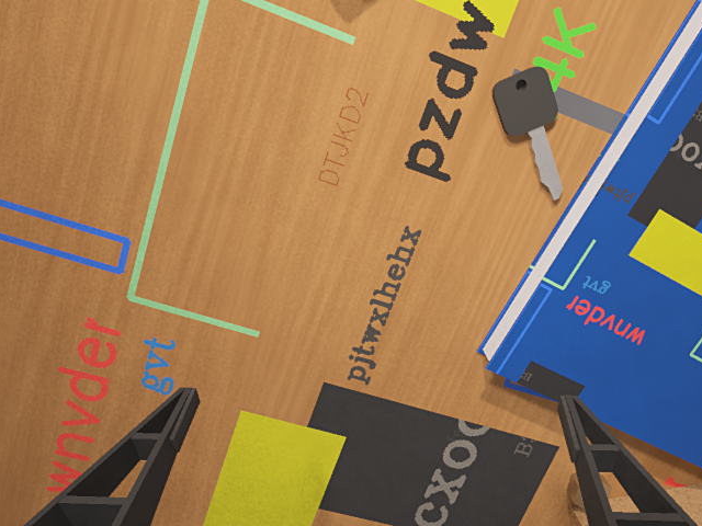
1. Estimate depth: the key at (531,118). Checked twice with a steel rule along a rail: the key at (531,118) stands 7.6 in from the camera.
The depth is 7.6 in.
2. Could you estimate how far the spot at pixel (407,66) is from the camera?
Depth: 7.5 in.
